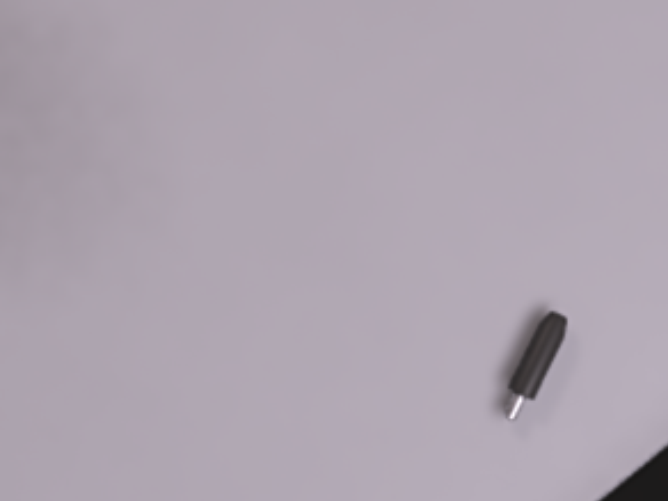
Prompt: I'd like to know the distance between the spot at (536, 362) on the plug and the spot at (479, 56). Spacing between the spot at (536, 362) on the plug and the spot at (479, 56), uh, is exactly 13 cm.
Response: 13 cm

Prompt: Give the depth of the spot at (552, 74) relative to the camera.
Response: 43.6 cm

